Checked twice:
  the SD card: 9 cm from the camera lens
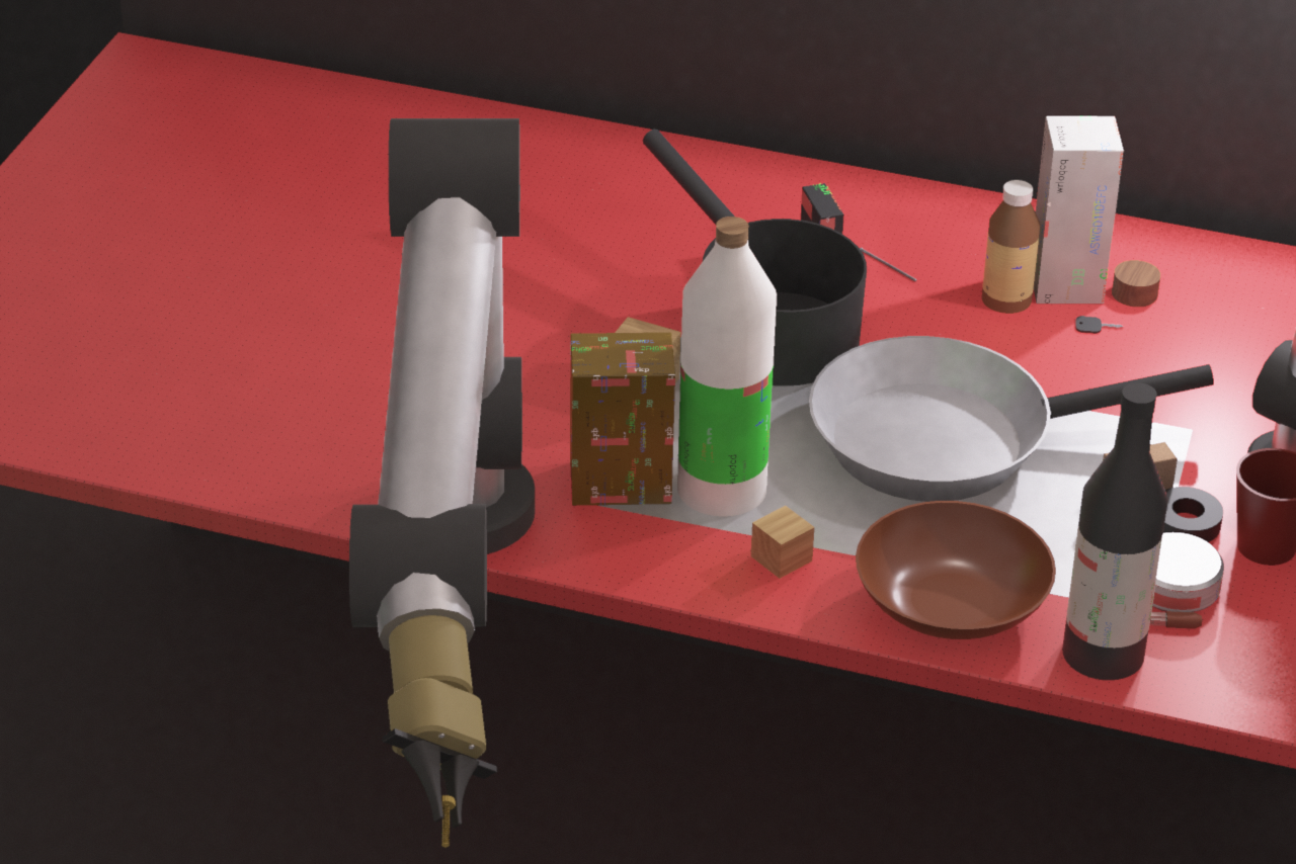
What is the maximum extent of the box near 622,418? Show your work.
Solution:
Distance ≈ 306.8 cm
Edge pixels: (622, 333), (622, 504)
Size in pixels = 504 − 333 = 171 px
Focal length ≈ 3170 px
True size = distance × size in pixels / focal length = 306.8 × 171 / 3170 = 16.5 cm
